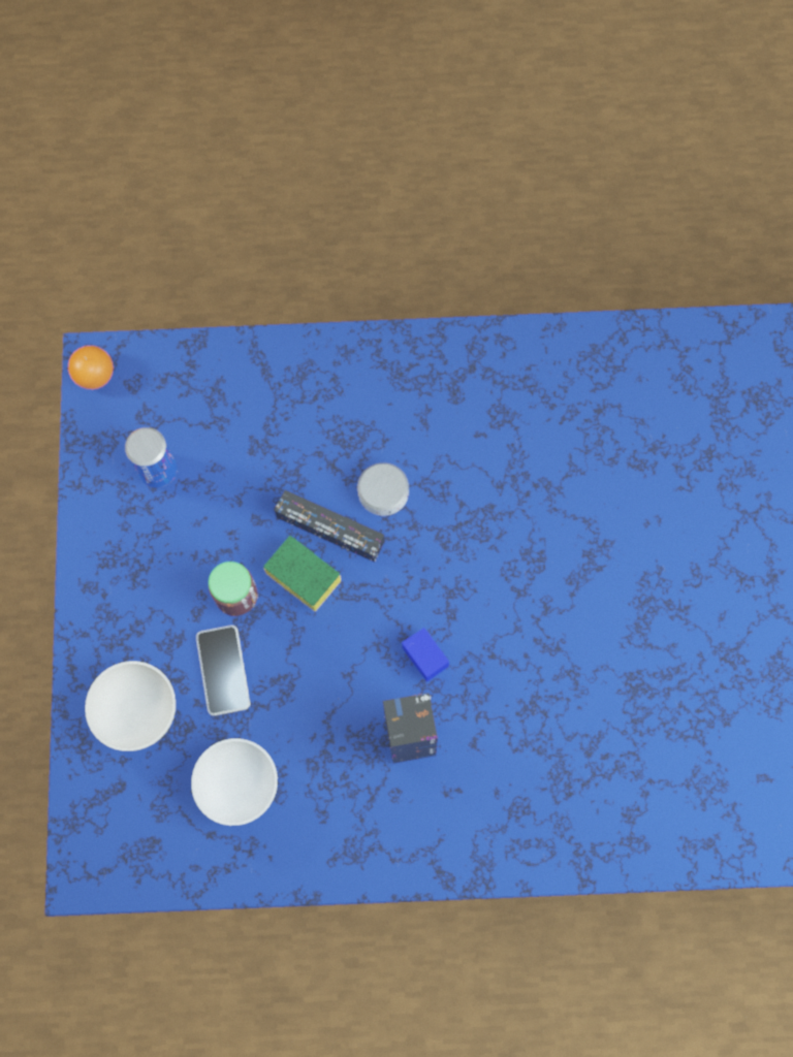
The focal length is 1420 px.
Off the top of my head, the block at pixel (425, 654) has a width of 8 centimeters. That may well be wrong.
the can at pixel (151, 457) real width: 6 centimeters
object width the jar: 7 centimeters
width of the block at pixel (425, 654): 5 centimeters
